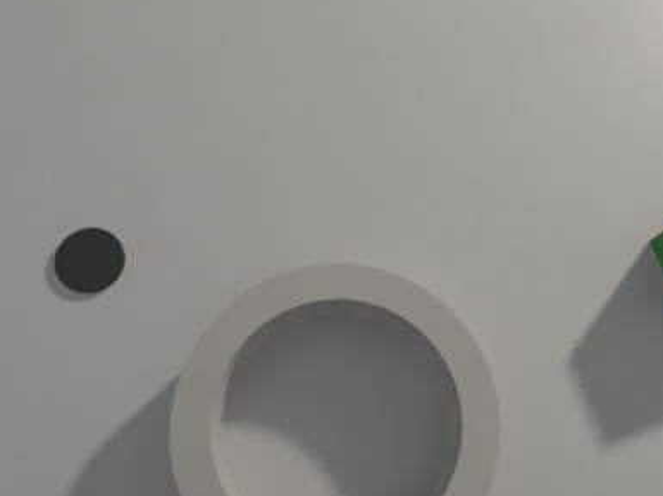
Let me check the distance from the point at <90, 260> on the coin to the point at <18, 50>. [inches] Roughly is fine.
around 4 inches
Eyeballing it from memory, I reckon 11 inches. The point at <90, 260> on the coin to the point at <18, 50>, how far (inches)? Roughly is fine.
around 4 inches
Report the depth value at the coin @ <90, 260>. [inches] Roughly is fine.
around 10 inches
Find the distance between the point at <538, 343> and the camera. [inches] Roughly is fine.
around 10 inches
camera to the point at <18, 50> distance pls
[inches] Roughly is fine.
around 11 inches
